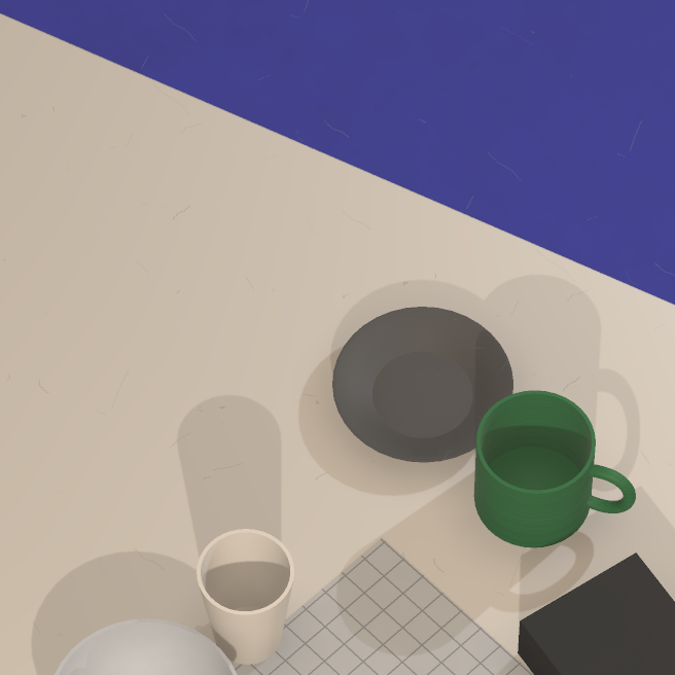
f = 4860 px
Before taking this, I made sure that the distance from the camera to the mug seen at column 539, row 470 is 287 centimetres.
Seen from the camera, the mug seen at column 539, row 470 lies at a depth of 287 centimetres.
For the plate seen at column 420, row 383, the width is 9 centimetres.
